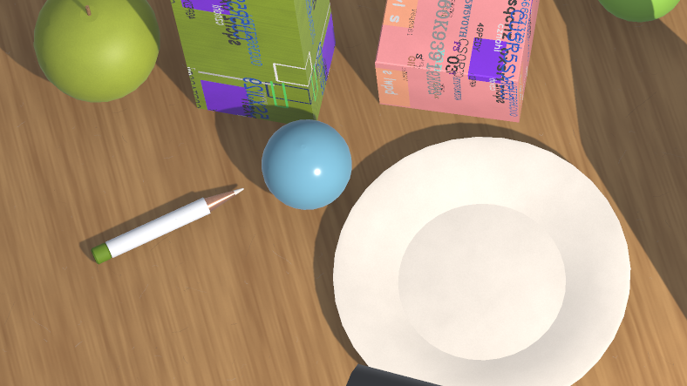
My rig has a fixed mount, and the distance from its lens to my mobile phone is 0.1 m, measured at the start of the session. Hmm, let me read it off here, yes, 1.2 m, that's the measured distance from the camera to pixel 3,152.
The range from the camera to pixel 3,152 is 1.2 m.
